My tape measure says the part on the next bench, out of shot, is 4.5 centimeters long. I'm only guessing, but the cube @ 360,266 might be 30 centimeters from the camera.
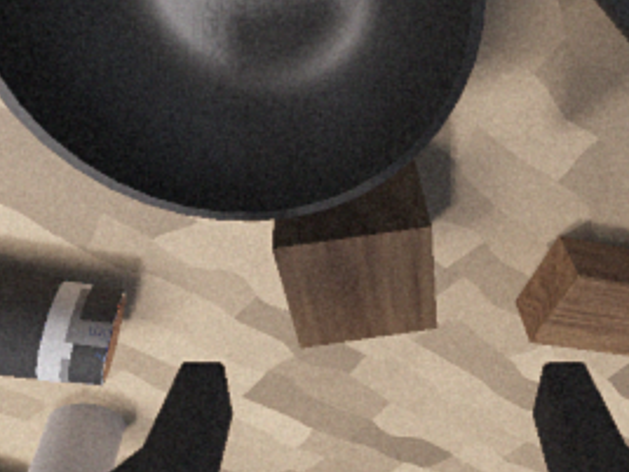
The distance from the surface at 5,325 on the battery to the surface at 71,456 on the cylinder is 8.4 centimeters.
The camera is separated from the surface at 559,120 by 18.2 centimeters.
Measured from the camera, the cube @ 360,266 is 16.5 centimeters away.
